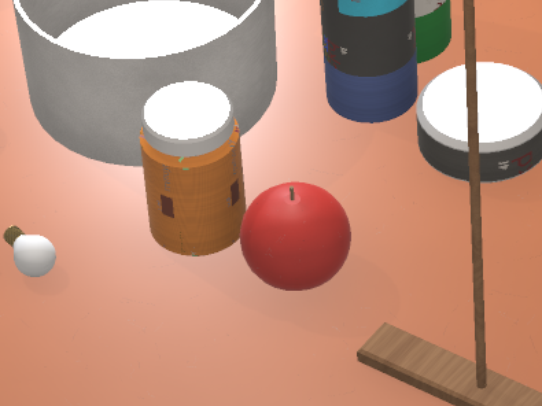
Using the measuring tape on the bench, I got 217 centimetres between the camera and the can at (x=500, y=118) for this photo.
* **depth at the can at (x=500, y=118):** 217 centimetres
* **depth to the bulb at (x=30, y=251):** 213 centimetres
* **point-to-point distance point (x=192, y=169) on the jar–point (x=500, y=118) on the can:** 19 centimetres
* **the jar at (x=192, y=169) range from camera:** 209 centimetres
